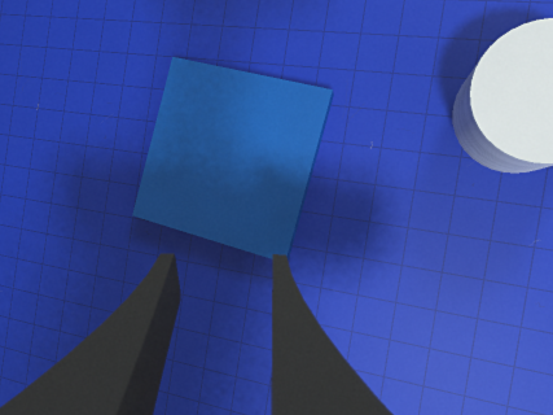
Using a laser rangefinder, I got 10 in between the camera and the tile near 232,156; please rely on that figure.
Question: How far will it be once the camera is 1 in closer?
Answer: 9 in

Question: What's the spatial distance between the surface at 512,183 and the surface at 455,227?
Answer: around 1.5 in

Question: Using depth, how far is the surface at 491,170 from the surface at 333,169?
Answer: around 3.3 in

